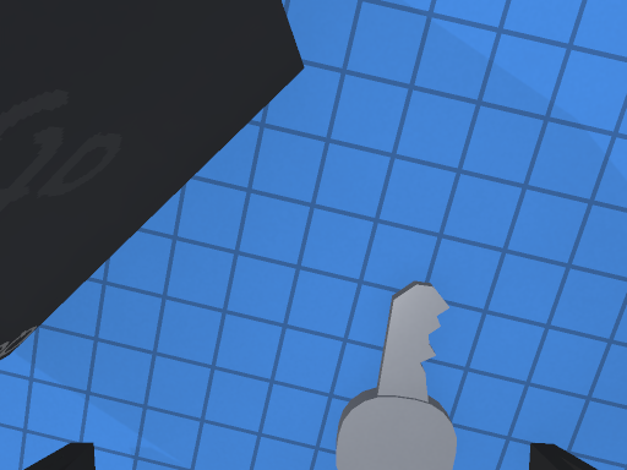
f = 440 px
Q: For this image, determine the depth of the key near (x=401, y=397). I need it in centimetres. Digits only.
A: 7.1
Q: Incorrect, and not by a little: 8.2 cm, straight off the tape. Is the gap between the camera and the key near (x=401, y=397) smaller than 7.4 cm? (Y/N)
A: N
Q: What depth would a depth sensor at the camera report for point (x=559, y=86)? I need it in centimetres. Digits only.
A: 7.4
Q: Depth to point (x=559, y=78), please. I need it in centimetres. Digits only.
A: 7.4
